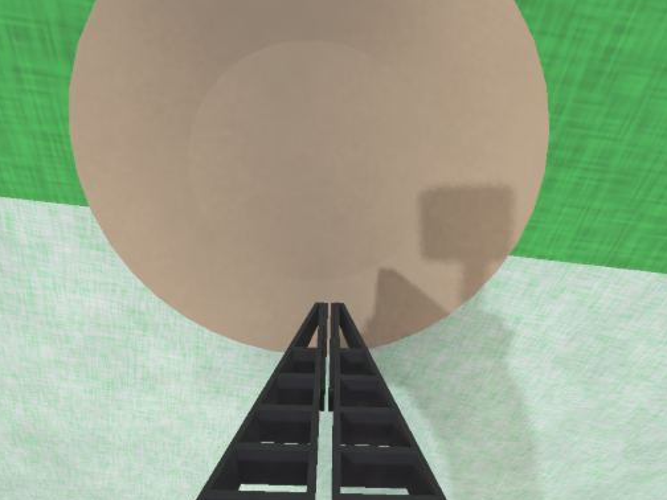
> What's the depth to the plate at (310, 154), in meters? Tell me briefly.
Roughly 0.226 meters.
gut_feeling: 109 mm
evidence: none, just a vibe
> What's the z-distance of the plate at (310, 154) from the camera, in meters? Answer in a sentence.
That's 0.226 meters.
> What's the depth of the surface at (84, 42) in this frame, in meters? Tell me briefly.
Looks like 0.179 meters.
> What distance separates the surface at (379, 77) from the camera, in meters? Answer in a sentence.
The camera is 0.204 meters from the surface at (379, 77).
